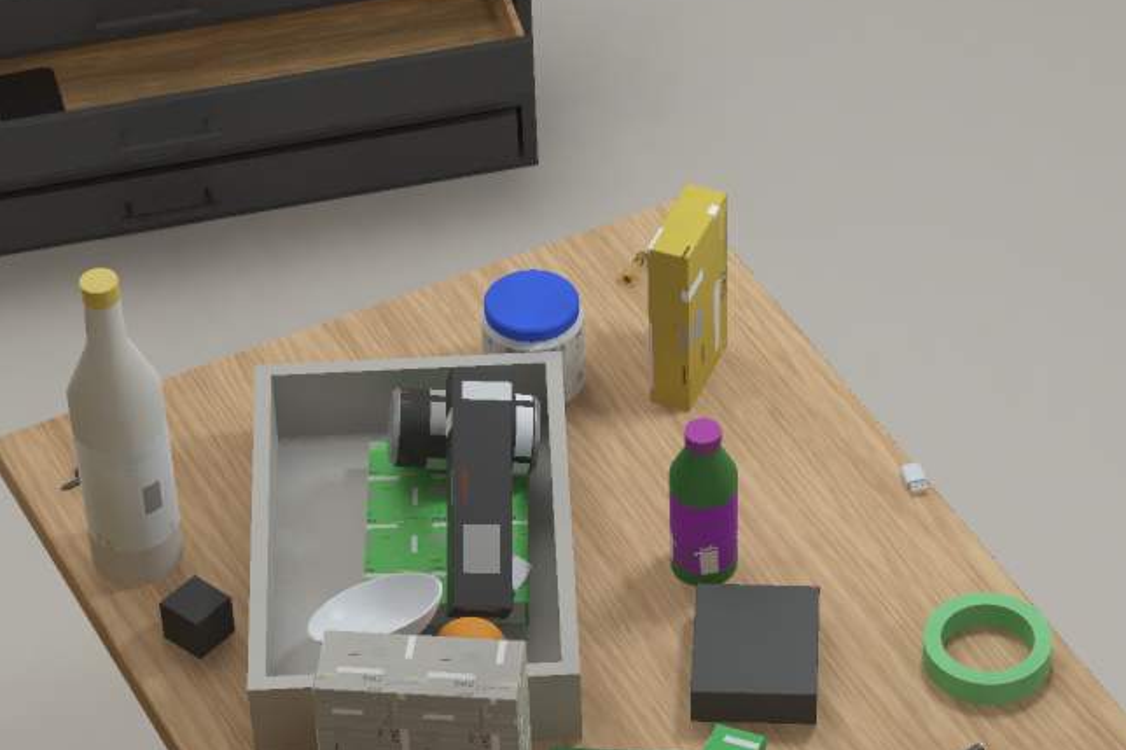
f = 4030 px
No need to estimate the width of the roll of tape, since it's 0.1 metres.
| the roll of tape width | 0.1 metres |
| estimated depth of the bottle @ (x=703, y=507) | 3.2 metres |
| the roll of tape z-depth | 3.2 metres |
